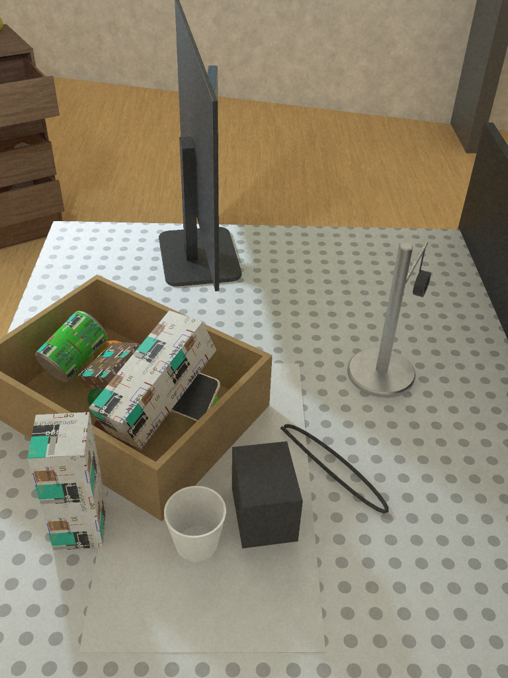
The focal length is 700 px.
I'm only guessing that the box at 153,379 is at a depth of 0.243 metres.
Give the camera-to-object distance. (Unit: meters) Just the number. 1.054
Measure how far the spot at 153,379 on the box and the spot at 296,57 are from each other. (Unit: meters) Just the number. 3.28
